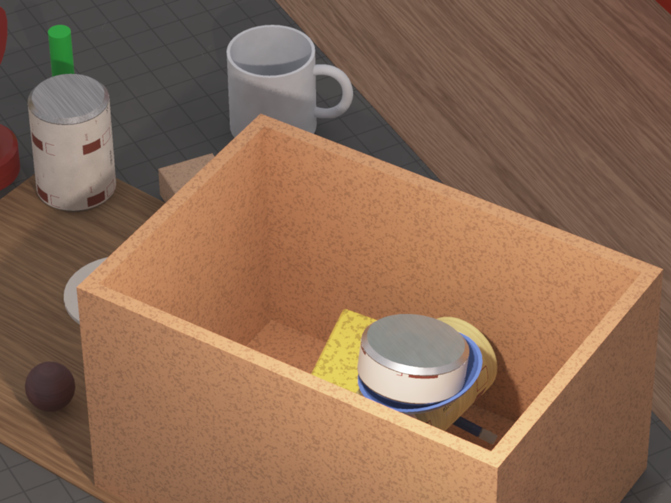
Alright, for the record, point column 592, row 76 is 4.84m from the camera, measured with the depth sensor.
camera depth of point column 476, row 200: 2.85m
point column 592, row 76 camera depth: 4.84m
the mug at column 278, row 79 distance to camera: 3.28m
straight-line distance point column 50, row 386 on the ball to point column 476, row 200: 0.49m
